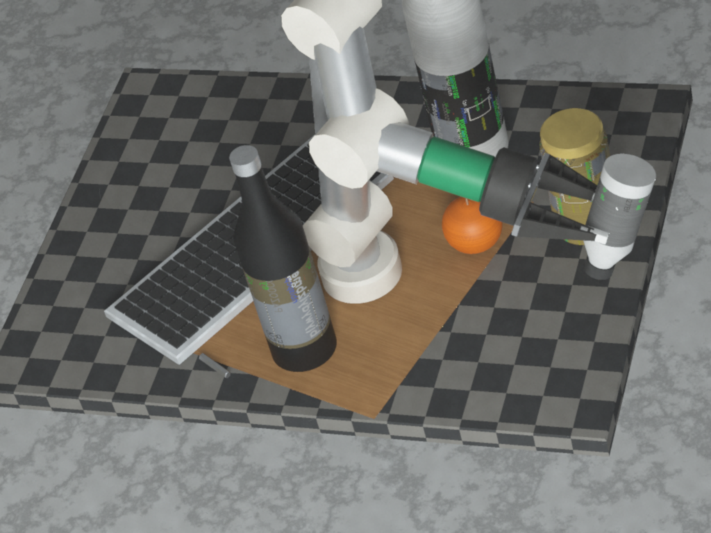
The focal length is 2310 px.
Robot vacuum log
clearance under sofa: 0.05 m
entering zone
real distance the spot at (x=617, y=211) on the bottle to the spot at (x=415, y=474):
1.18 m.
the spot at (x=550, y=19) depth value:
4.04 m.
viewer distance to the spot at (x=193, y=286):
2.69 m.
